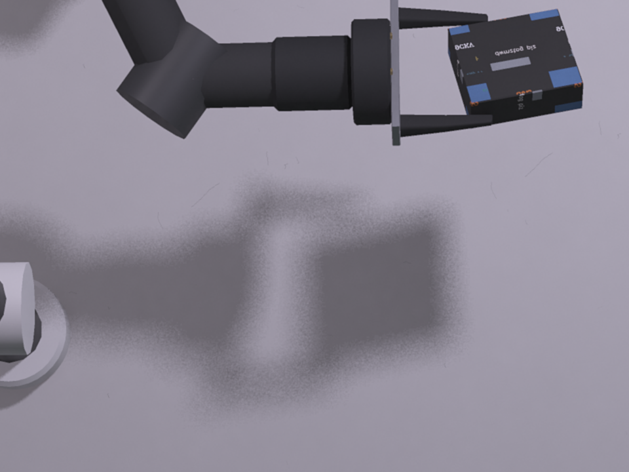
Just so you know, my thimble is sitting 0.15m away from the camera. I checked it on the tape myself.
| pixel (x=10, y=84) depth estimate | 2.03m |
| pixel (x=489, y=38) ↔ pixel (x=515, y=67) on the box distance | 0.03m |
